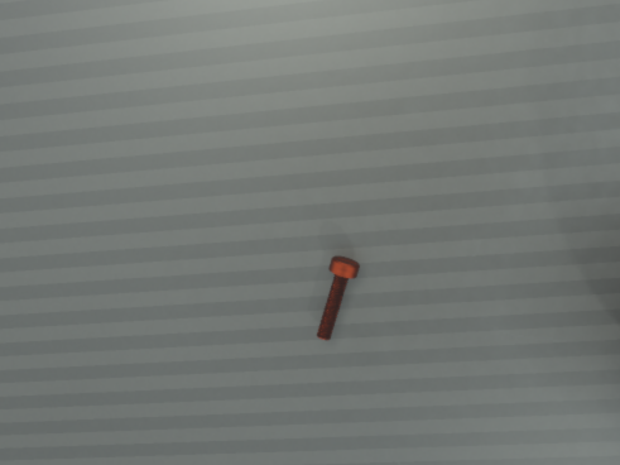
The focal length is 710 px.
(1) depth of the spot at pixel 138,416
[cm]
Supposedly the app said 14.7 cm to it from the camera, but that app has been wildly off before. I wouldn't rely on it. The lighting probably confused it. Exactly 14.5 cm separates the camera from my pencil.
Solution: 20.3 cm
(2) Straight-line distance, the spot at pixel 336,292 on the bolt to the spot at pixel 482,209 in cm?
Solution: 4.3 cm
